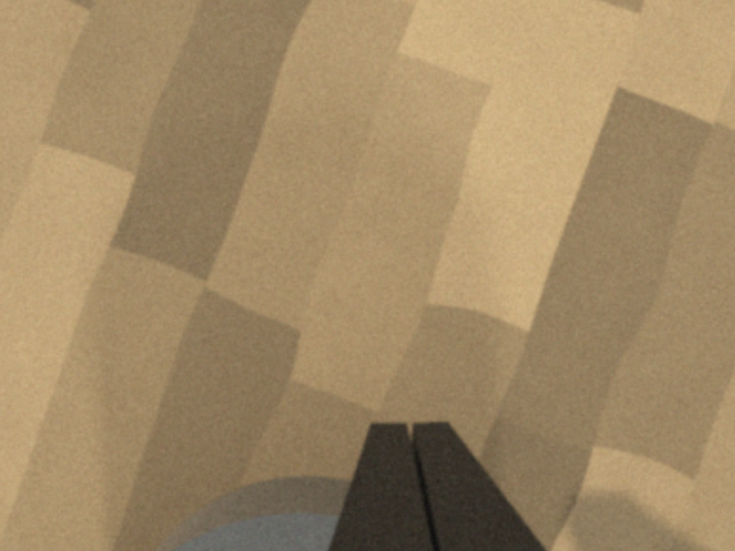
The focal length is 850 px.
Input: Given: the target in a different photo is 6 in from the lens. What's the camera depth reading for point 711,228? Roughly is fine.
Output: Maybe 10 in.
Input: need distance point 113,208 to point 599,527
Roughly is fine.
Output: approx 7 in
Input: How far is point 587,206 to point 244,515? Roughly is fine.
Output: Roughly 5 in.
